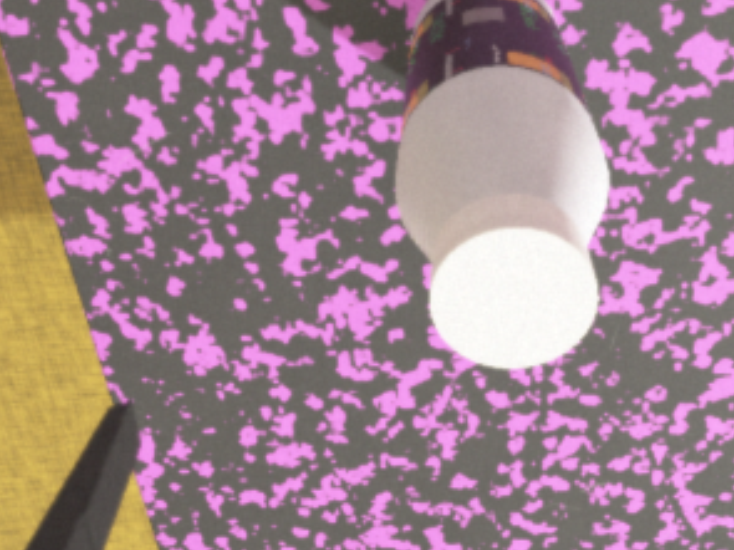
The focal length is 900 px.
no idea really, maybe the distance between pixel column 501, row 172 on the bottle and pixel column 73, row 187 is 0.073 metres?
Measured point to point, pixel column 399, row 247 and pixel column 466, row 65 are 0.129 metres apart.
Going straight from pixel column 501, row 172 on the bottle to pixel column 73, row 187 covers 0.198 metres.
